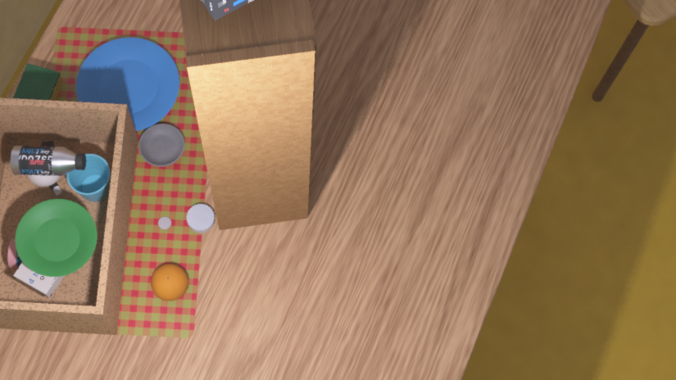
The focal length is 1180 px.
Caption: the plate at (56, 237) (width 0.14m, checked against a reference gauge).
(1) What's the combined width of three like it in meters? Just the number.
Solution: 0.42
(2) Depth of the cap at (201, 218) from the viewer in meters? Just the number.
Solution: 2.16
